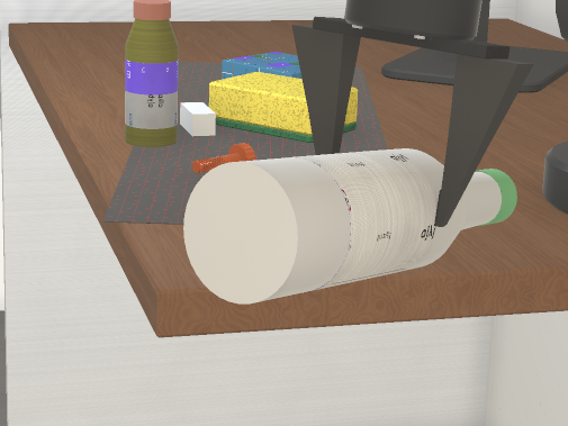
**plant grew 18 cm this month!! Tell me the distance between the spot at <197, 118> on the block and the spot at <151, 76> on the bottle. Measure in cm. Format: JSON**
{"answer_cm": 7}

